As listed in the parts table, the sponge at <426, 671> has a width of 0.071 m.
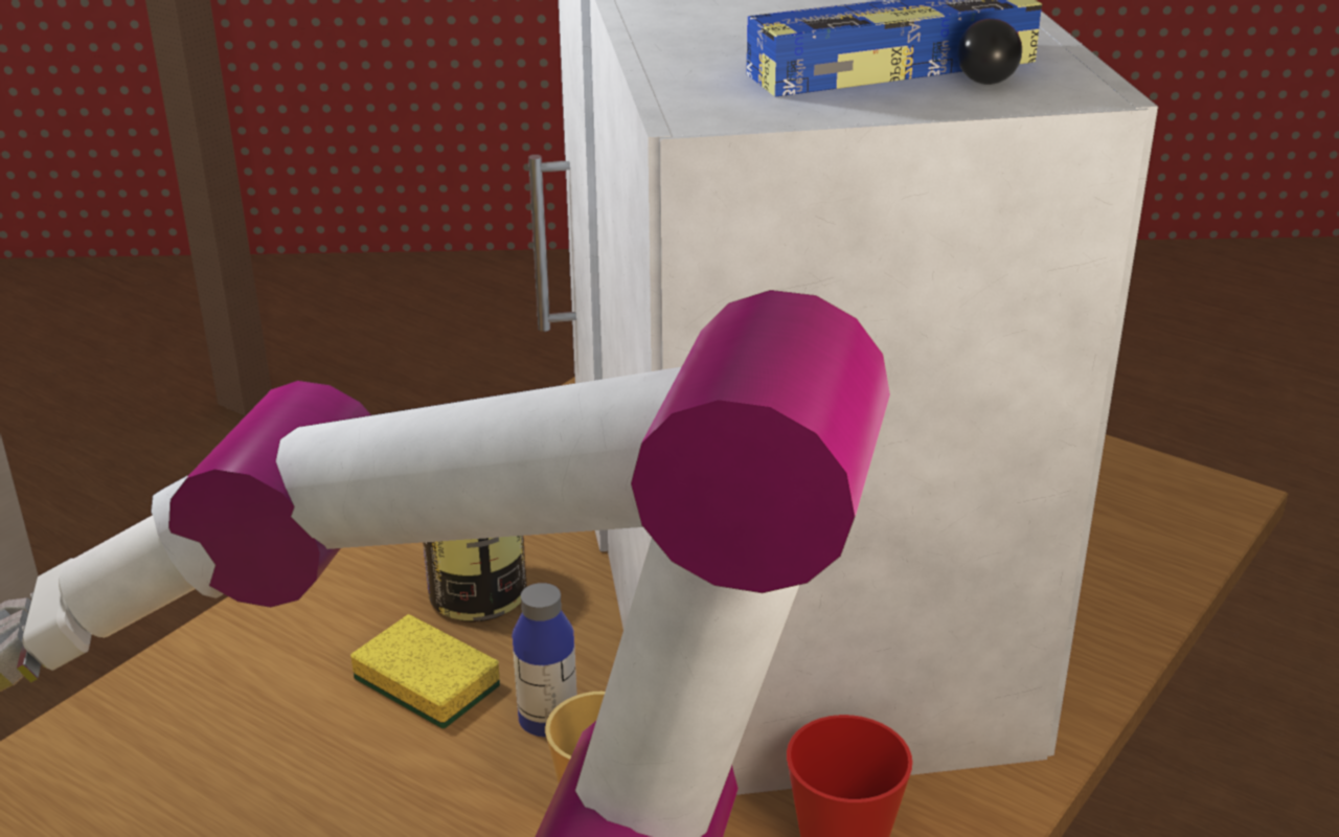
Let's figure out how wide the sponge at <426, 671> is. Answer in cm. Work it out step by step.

Real span = 7.1 cm, as given
Answer: 7.1 cm
